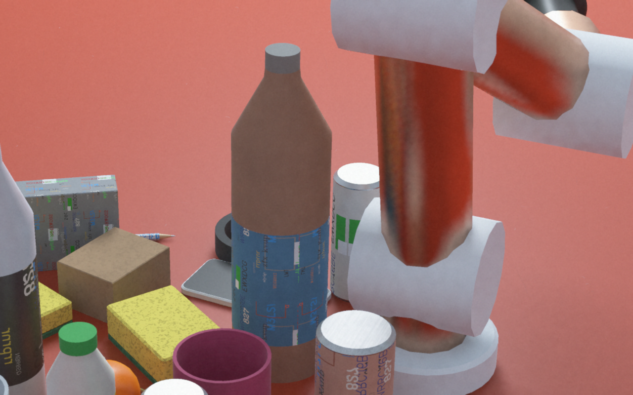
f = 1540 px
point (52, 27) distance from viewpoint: 7.1 ft
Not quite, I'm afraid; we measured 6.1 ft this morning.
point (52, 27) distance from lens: 6.1 ft
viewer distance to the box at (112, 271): 4.2 ft
